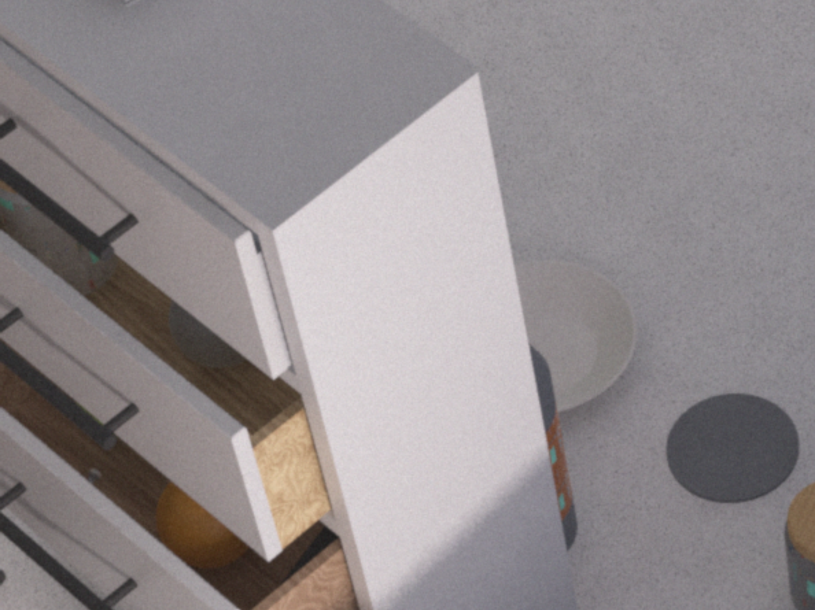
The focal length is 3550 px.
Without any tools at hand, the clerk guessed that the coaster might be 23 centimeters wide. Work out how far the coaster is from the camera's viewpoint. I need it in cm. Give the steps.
True size ≈ 10.3 cm
Edge pixels: (666, 448), (799, 448)
Apparent size = 799 − 666 = 133 px
Distance from the camera = focal length × true size / apparent size = 3550 × 10.3 / 133 = 274.9 cm
